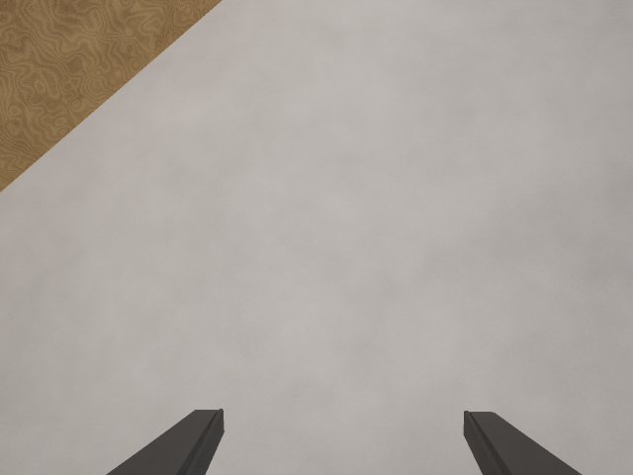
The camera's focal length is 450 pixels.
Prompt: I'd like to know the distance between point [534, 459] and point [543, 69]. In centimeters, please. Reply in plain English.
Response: As the crow flies, point [534, 459] to point [543, 69] is 20.7 cm.

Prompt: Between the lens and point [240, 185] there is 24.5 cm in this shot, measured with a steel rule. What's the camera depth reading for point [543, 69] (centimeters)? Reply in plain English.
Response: The camera depth at point [543, 69] is 24.3 cm.

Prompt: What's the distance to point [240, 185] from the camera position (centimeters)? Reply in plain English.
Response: The z-distance from the camera to point [240, 185] is 24.5 cm.

